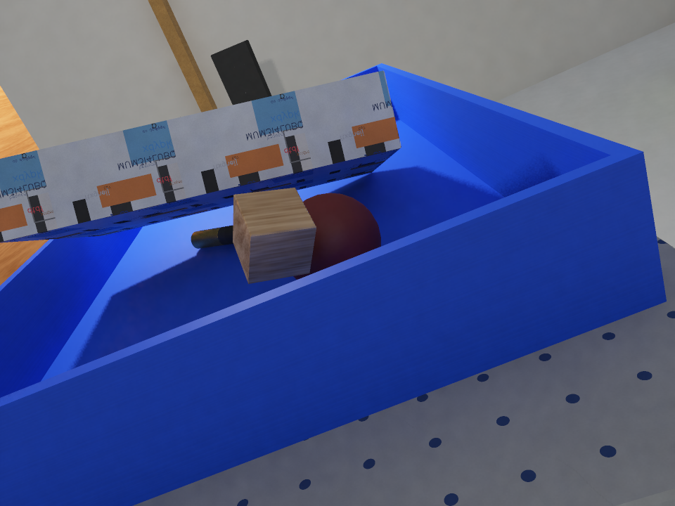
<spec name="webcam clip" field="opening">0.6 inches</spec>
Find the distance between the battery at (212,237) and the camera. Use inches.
Around 21.7 inches.
